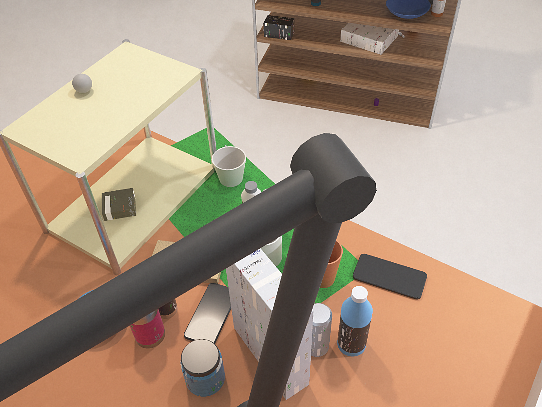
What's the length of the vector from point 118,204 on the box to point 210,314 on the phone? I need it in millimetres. roughly 391 millimeters
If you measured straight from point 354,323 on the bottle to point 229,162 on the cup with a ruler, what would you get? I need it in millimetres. roughly 634 millimeters
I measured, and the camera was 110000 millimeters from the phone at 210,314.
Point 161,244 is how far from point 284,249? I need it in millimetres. roughly 299 millimeters
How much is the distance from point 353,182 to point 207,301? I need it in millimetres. roughly 796 millimeters
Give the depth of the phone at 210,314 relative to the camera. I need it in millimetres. That 110000 millimeters doesn't fit this picture. I'd estimate 1294 millimeters.
